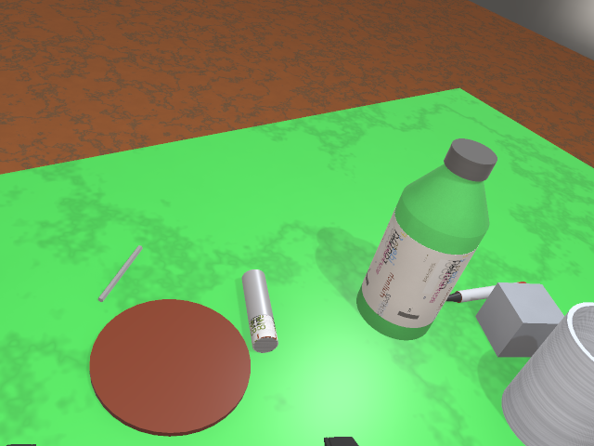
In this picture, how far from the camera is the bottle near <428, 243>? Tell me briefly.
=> About 366 millimetres.
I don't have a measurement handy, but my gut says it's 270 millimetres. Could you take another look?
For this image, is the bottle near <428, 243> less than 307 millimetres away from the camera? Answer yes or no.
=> No.
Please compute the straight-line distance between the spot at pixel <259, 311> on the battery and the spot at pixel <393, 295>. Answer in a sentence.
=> They're about 98 millimetres apart.
